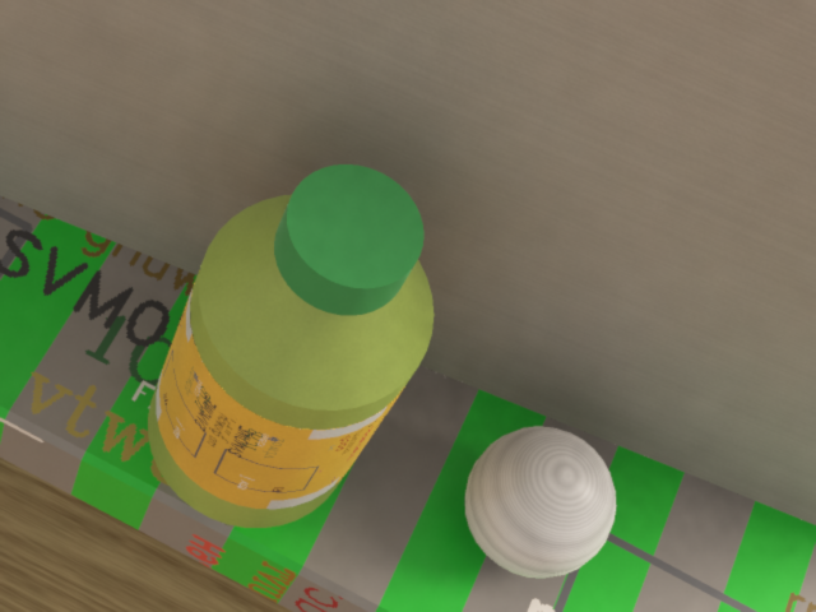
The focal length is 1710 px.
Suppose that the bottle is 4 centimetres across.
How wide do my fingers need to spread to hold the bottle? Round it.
4 centimetres
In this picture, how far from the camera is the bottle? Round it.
28 centimetres
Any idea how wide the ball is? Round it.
3 centimetres
